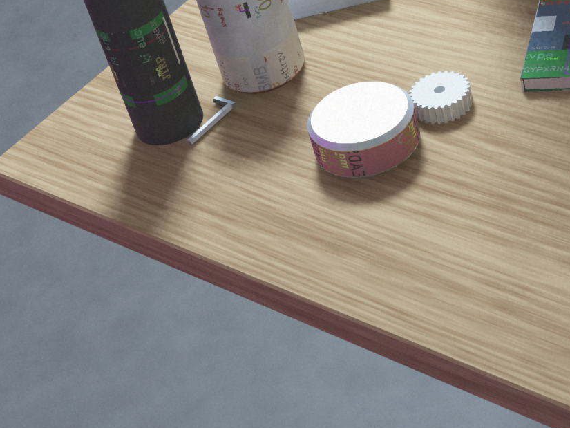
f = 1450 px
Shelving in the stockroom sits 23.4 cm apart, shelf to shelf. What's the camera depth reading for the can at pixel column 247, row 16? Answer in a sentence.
That's 118.7 cm.
